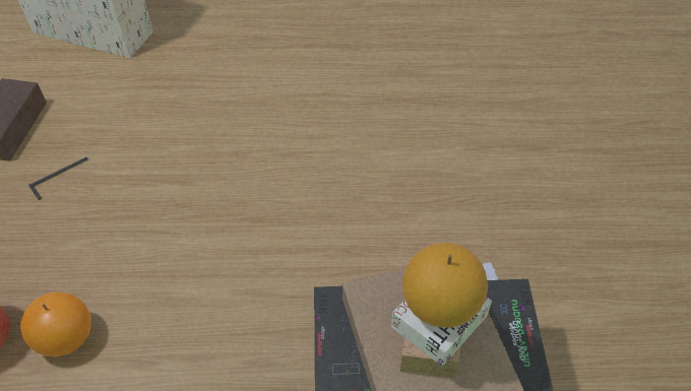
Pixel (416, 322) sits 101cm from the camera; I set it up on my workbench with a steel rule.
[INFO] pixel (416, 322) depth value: 101cm
